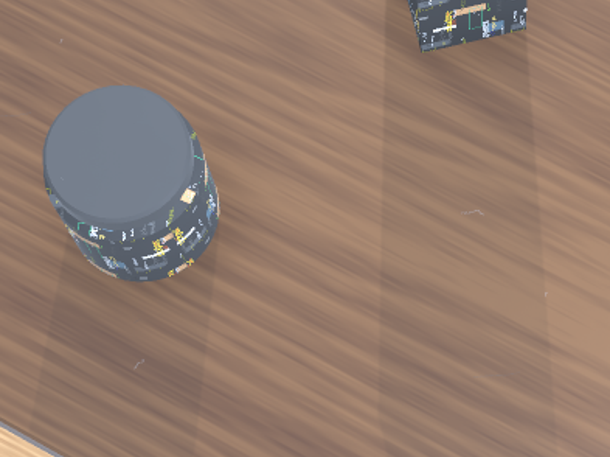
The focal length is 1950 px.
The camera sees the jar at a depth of 103.7 cm.
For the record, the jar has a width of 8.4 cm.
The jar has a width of 8.4 cm.
